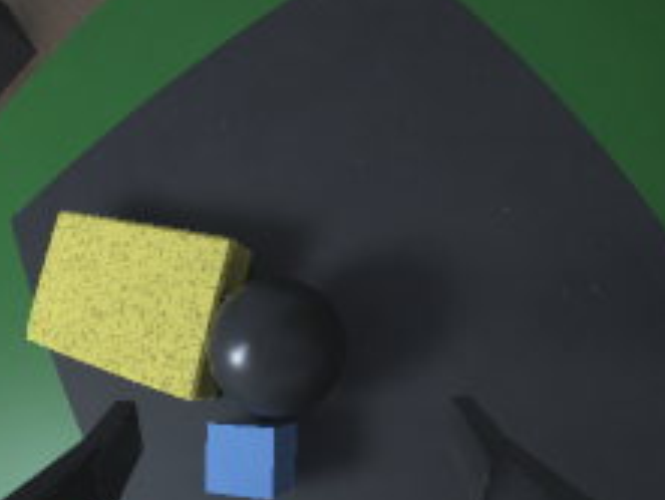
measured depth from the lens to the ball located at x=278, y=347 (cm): 17.5
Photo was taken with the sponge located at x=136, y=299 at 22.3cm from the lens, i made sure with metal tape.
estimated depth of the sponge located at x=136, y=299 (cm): 22.3
